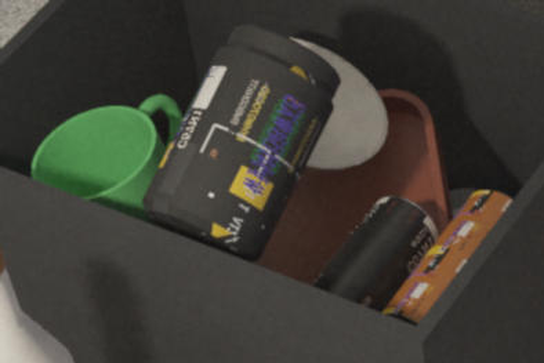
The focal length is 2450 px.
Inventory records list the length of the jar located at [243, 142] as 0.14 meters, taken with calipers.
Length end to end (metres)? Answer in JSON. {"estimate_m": 0.14}
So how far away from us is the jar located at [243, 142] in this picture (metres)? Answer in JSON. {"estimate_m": 1.53}
